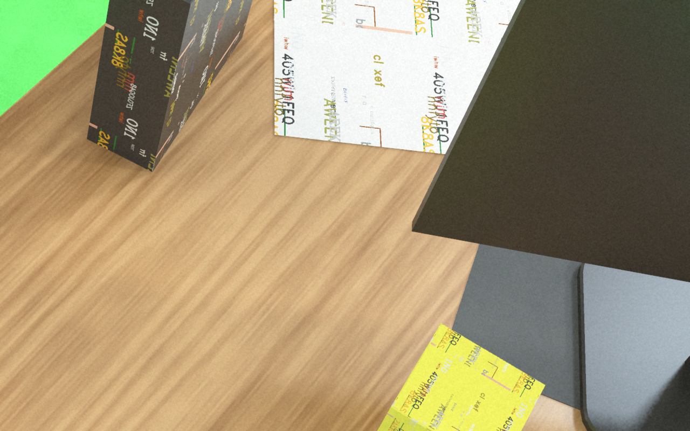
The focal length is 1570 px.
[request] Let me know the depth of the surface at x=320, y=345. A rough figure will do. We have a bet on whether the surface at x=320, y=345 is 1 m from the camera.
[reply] 1.16 m
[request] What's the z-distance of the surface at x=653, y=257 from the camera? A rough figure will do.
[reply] 1.1 m
